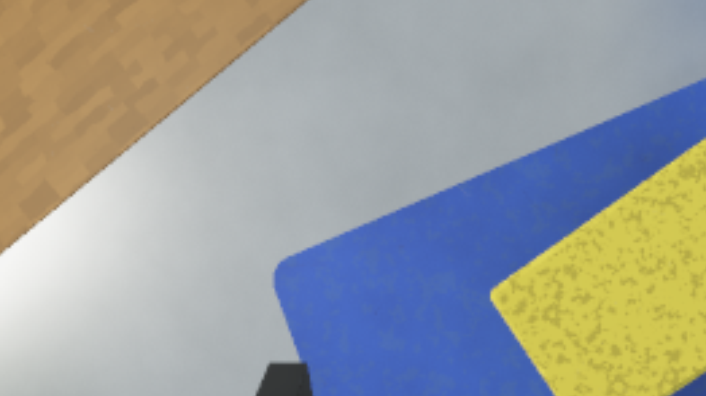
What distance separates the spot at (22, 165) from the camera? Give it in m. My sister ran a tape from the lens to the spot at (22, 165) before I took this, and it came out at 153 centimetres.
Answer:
1.53 metres
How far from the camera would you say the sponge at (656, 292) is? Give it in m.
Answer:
0.276 metres
